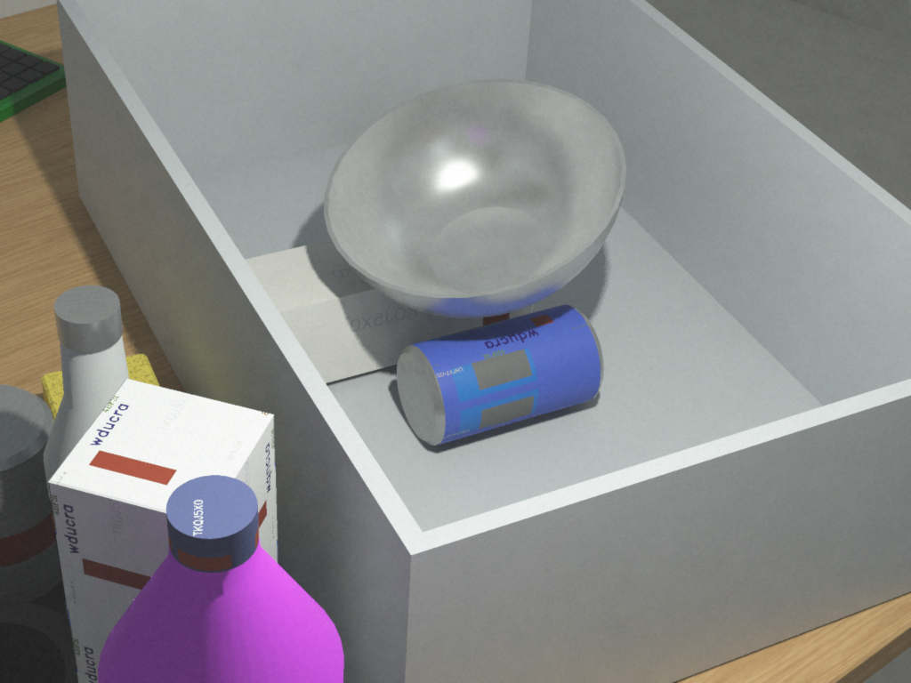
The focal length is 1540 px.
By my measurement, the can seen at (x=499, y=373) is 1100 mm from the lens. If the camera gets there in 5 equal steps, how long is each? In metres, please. 0.22 m
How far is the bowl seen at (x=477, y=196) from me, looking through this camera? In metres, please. 1.197 m
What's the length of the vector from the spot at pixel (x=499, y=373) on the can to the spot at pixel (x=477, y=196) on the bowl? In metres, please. 0.167 m
